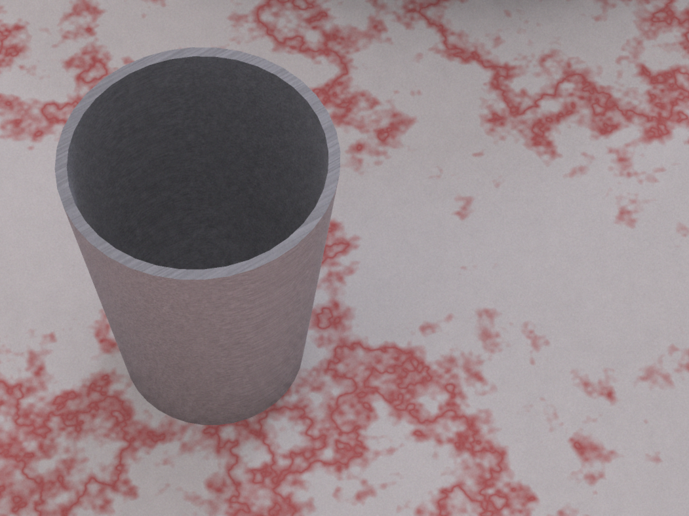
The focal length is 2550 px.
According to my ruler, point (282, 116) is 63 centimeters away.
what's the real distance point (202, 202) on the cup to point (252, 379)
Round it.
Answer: 5 centimeters
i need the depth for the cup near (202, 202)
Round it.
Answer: 67 centimeters
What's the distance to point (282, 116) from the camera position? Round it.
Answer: 63 centimeters
